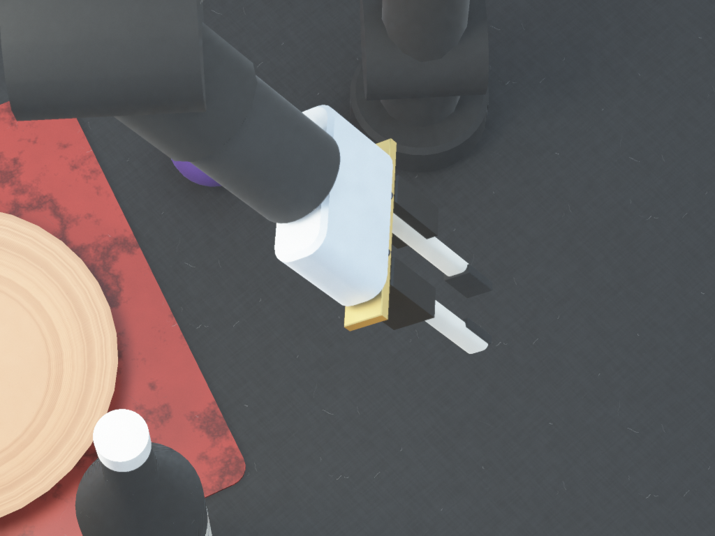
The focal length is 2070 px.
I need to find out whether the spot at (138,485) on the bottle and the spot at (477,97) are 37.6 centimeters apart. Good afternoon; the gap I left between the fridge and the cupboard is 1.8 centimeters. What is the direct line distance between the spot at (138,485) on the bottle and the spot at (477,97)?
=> Just about 48.3 centimeters.
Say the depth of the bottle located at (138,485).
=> Depth: 115.3 centimeters.
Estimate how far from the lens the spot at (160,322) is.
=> I'd say 147.2 centimeters.
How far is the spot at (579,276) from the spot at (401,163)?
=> My estimate is 15.3 centimeters.
